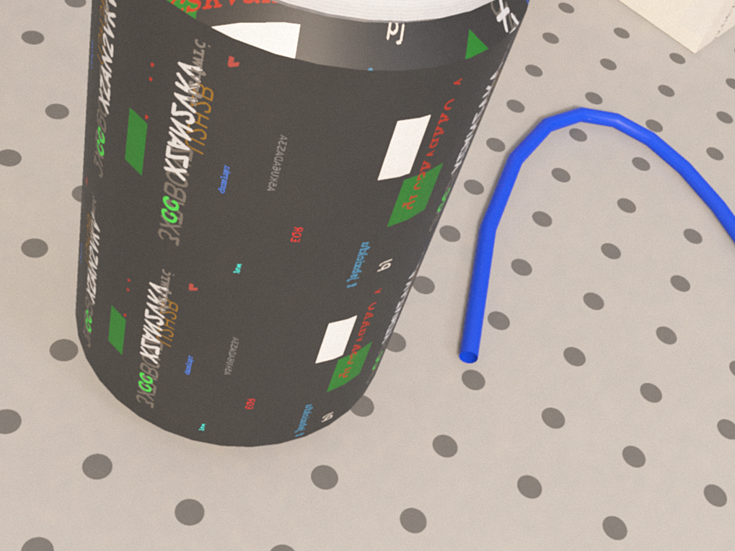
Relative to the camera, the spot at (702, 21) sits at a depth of 38.9cm.
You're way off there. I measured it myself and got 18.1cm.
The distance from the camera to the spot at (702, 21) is 18.1cm.
